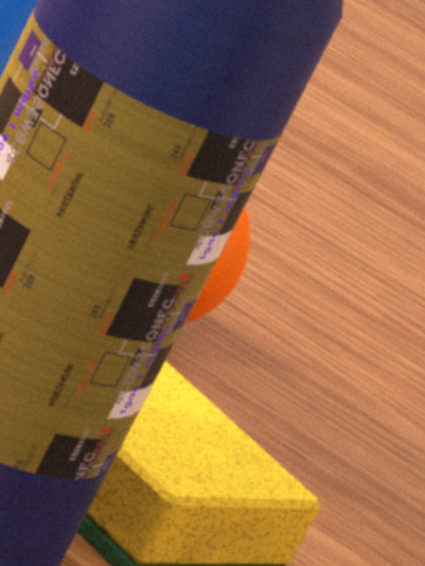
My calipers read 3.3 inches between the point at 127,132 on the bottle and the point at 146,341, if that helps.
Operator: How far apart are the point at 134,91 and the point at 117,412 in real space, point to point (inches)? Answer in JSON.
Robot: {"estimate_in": 5}
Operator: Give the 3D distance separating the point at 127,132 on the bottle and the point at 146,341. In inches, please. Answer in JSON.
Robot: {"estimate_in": 3.3}
